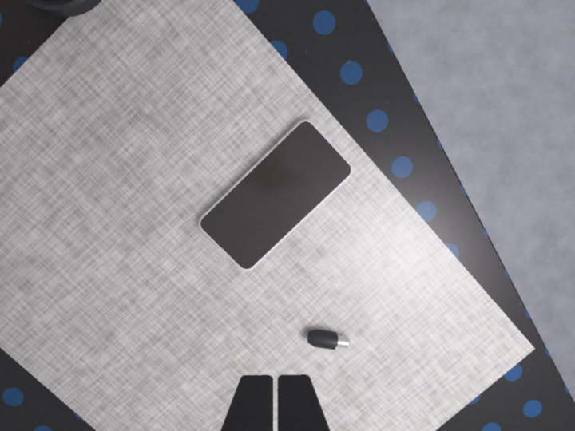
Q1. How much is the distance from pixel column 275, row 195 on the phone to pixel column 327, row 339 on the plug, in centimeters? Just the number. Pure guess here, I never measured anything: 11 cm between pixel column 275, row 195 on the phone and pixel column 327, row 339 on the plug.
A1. 14.7

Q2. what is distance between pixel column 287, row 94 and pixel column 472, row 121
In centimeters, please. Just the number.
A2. 86.9

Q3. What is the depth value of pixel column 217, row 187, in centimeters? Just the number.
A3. 37.8

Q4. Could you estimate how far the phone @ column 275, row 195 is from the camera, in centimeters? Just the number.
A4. 37.3

